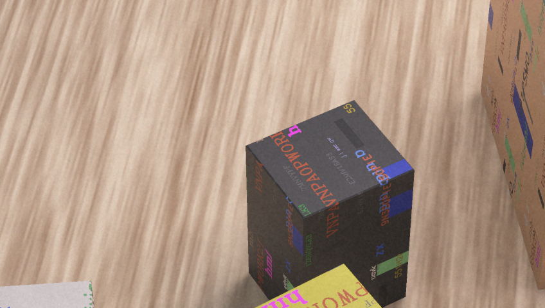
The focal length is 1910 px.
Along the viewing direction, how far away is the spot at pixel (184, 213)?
about 124.2 cm

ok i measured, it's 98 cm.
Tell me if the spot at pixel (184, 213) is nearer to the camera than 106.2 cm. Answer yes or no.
yes

